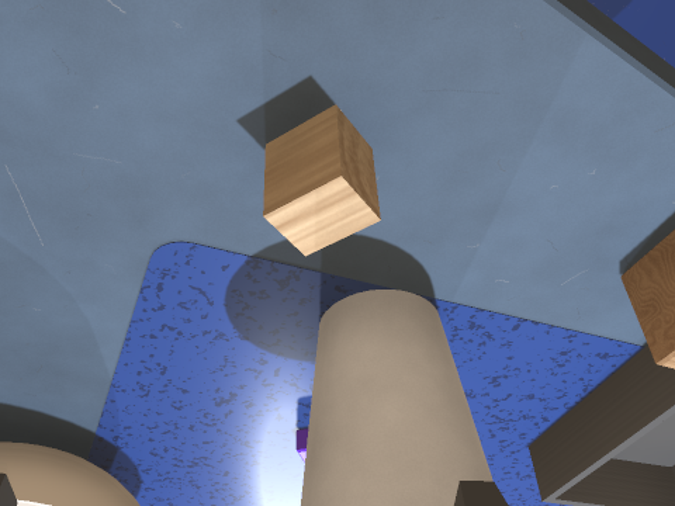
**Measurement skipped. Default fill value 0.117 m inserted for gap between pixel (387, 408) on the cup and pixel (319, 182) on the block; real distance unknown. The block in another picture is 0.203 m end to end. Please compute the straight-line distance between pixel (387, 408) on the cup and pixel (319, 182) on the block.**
0.102 m

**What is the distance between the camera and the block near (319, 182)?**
0.234 m

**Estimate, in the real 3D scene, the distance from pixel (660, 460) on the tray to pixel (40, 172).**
0.42 m

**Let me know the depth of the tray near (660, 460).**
0.476 m

